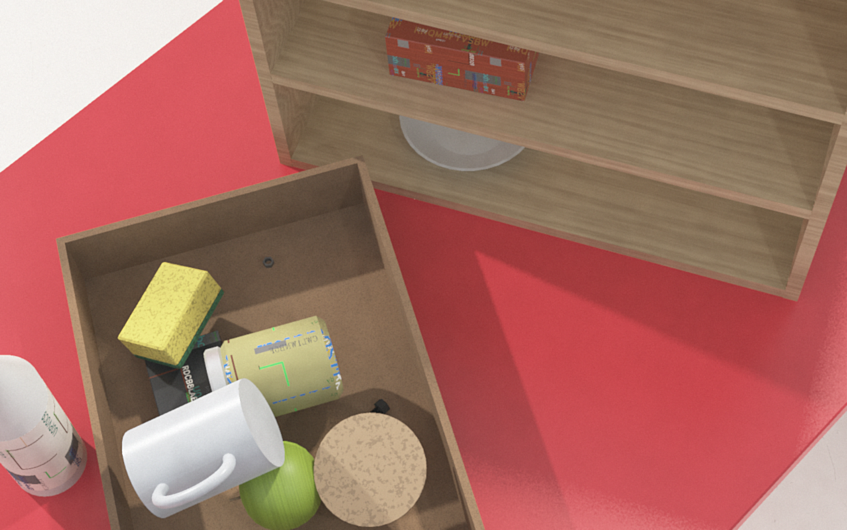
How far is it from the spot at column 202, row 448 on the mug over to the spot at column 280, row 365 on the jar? approximately 115 millimeters
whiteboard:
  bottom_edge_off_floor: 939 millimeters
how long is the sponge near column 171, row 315 approximately 94 millimeters
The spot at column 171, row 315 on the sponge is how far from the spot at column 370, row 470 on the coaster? approximately 235 millimeters
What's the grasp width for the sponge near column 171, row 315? approximately 64 millimeters
